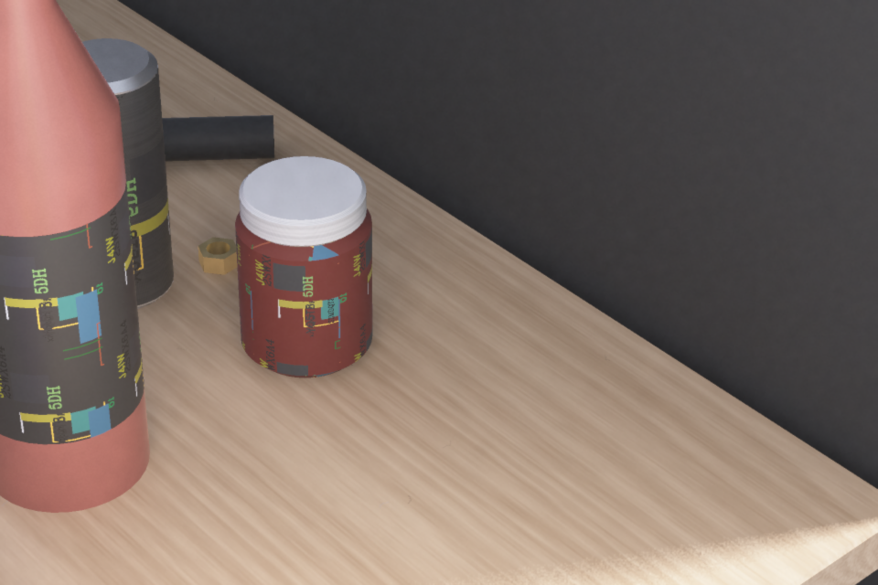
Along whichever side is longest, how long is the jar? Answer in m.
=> 0.108 m.
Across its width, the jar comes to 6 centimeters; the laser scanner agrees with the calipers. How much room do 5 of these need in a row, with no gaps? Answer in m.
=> 0.3 m.
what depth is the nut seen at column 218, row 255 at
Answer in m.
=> 0.986 m.
